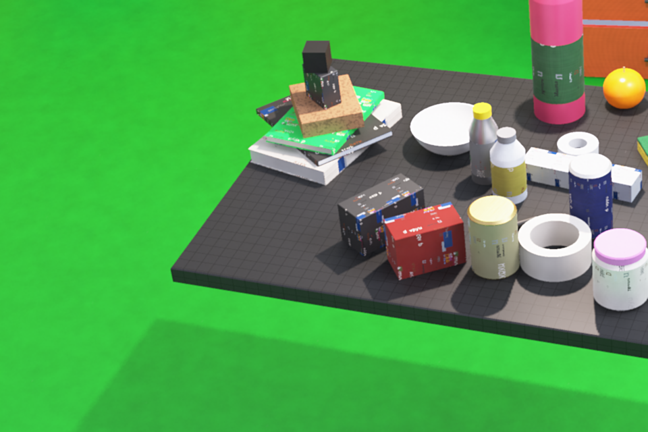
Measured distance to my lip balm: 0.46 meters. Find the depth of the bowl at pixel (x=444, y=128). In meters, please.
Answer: 2.95 meters.
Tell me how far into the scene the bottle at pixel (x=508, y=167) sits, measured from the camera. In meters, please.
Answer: 2.72 meters.
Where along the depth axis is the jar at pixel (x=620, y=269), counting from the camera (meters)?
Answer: 2.46 meters.
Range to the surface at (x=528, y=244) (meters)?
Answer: 2.59 meters.
